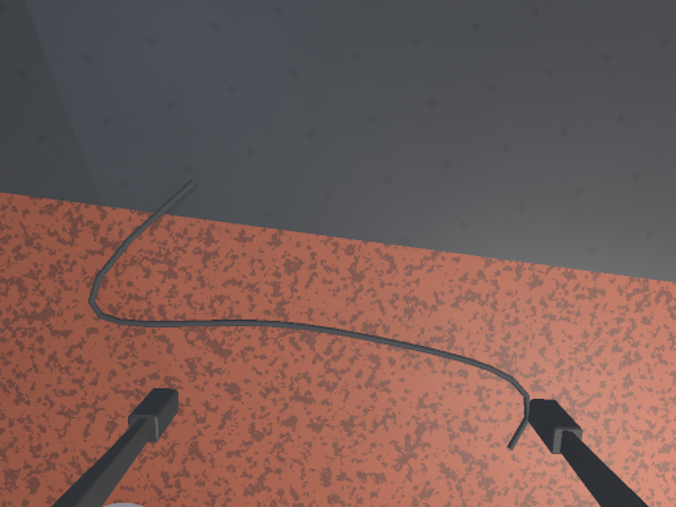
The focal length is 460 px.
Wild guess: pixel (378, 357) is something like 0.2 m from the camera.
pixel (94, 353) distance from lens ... 0.262 m
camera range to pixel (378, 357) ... 0.272 m
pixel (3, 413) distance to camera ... 0.261 m
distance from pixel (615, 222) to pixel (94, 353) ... 0.317 m
